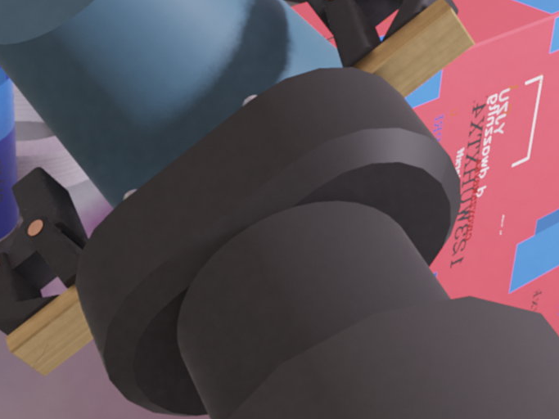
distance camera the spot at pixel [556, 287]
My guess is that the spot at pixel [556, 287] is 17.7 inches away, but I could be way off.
21.1 inches
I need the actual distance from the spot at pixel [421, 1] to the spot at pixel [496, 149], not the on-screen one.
6.3 inches
